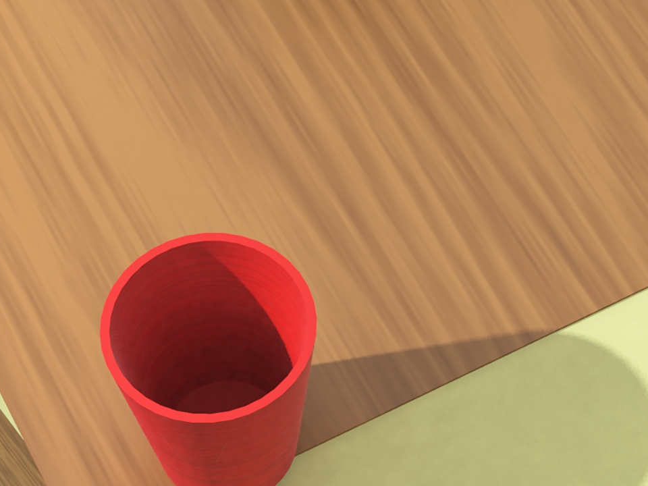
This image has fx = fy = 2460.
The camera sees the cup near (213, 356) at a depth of 84 cm.
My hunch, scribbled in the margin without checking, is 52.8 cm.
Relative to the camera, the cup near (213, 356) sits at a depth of 84 cm.
